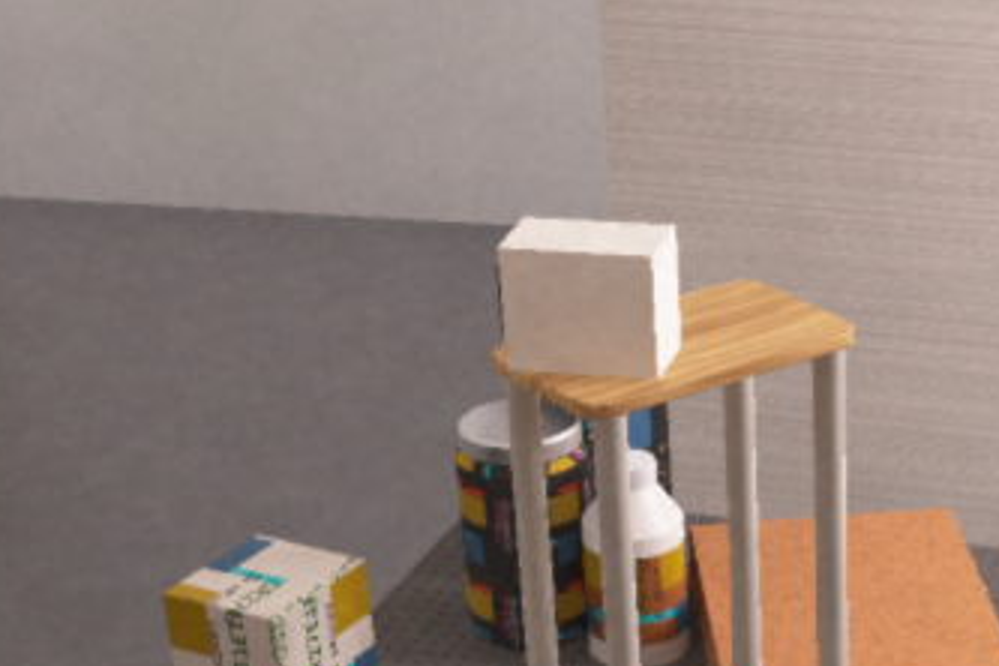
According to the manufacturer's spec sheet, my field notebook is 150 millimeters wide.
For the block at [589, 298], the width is 79 millimeters.
